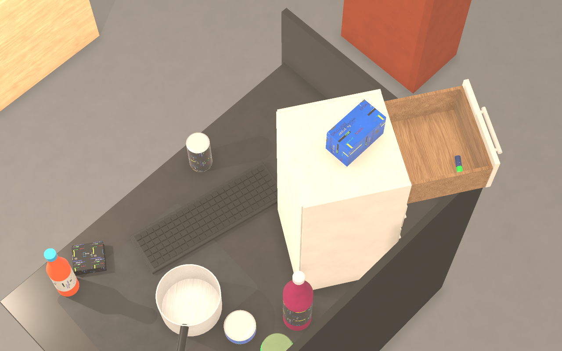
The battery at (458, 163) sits 2.3 metres from the camera.
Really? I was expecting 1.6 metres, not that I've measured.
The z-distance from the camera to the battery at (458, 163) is 2.3 metres.
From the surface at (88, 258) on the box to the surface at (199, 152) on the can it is 0.4 metres.
